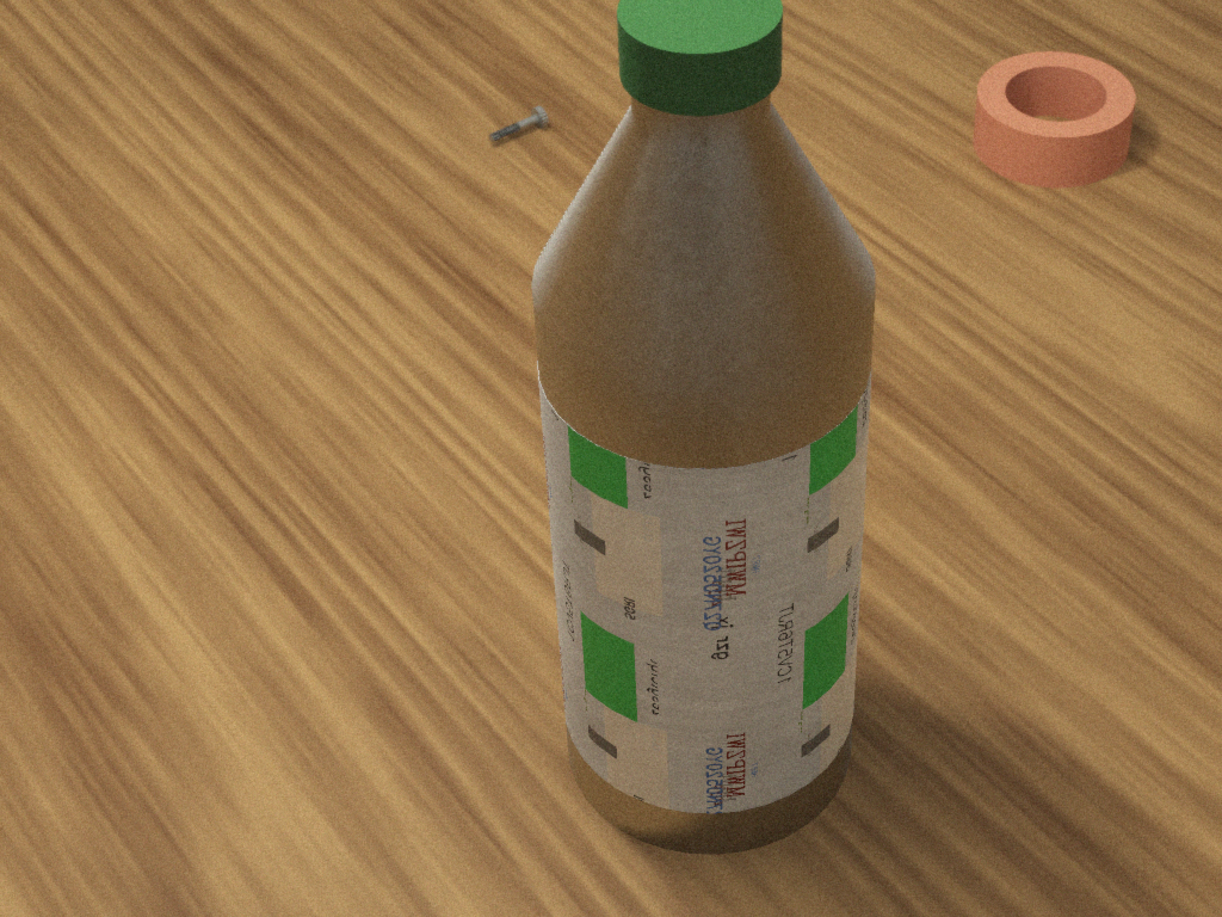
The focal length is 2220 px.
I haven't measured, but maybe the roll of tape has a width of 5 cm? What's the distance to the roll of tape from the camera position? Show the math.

Actual size ≈ 4.8 cm
Endpoints: (975, 112), (1131, 126)
Size in pixels = √((1131 − 975)² + (126 − 112)²) = 157 px
Depth = focal length × actual size / size in pixels = 2220 × 4.8 / 157 = 67.9 cm
